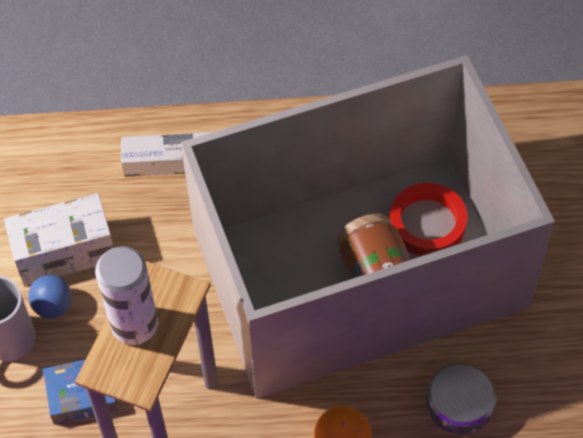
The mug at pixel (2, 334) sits 178 cm from the camera.
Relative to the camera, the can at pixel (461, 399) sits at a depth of 178 cm.
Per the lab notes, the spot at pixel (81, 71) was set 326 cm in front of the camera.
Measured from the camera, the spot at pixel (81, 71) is 326 cm away.
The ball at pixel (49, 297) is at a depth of 192 cm.
